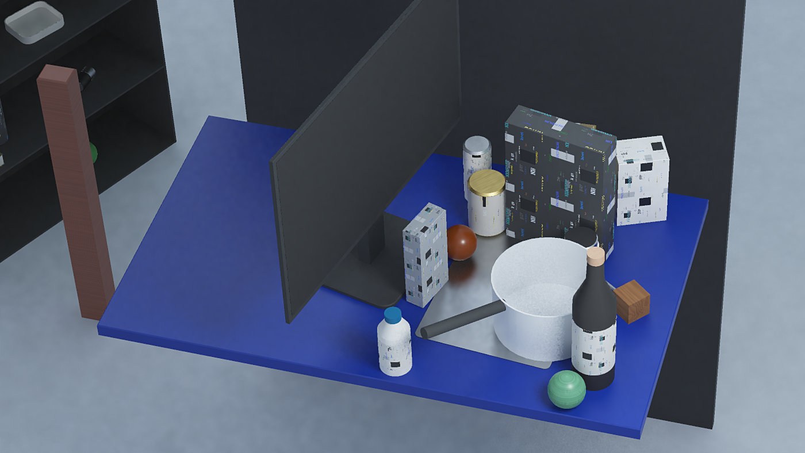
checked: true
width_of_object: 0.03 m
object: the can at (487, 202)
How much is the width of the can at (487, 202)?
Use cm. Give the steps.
True size = 3.0 cm (given)
There's nothing to calculate: the width is 3.0 cm.
